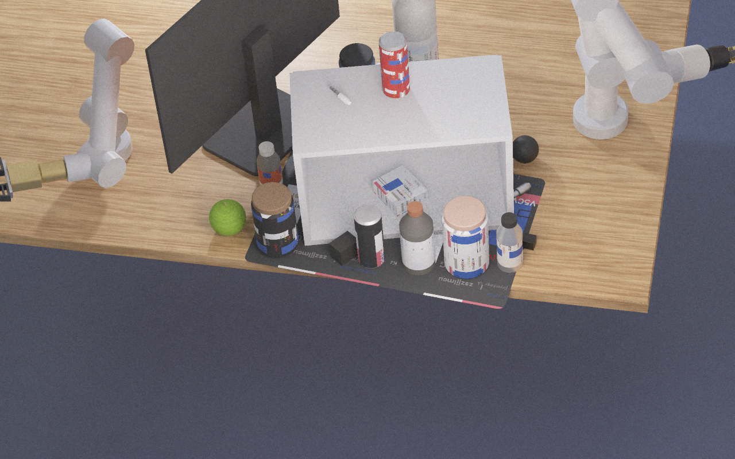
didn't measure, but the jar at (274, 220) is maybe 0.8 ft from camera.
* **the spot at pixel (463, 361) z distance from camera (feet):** 16.1
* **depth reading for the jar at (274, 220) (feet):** 13.4
